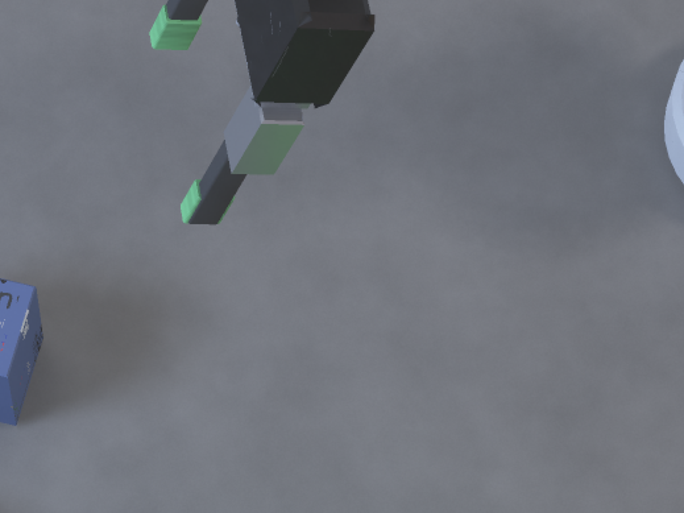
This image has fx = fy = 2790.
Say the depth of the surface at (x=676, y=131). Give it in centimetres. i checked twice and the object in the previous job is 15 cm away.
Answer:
138.3 cm
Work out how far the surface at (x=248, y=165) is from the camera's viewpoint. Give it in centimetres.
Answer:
103.3 cm
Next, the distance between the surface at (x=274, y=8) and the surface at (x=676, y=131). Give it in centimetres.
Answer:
44.5 cm
